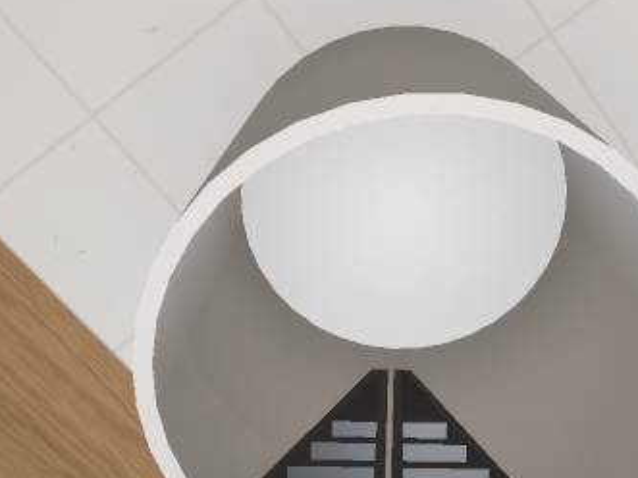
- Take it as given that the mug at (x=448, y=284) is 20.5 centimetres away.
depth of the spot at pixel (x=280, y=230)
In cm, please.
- ~20.2 centimetres
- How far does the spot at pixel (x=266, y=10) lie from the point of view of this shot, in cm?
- ~18.6 centimetres
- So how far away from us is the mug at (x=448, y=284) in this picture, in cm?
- 20.5 centimetres
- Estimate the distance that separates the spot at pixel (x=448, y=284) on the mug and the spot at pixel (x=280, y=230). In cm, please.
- ~4.7 centimetres
